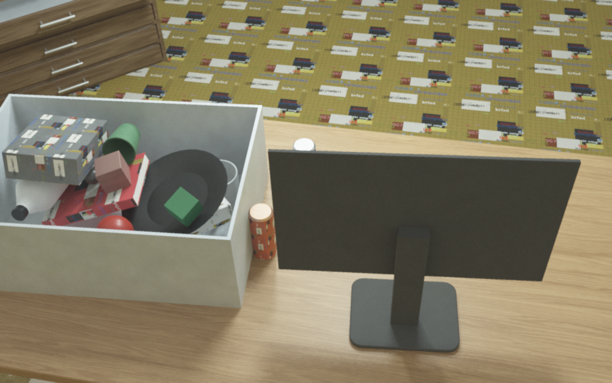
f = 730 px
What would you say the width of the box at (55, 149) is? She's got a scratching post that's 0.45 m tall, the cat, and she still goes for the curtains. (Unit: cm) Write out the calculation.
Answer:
Distance from the camera ≈ 157.0 cm
Edge pixels: (9, 144), (101, 153)
Size in the image = sqrt((101 - 9)^2 + (153 - 144)^2) = 92 px
Real size = distance from the camera * size in the image / focal length = 157.0 * 92 / 730 = 19.8 cm
